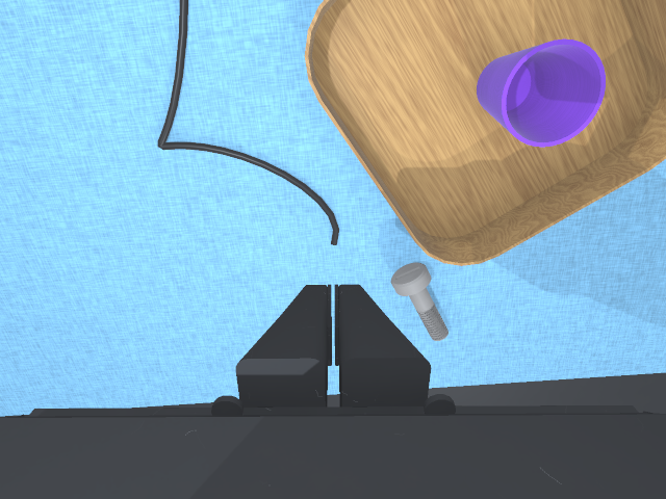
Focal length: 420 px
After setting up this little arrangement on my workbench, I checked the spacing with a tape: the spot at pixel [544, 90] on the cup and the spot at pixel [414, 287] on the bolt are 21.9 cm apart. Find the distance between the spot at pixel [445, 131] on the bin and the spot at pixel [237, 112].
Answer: approximately 20.5 cm
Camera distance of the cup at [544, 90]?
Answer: approximately 36.8 cm
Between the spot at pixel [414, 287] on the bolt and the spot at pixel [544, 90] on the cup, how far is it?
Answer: 21.9 cm
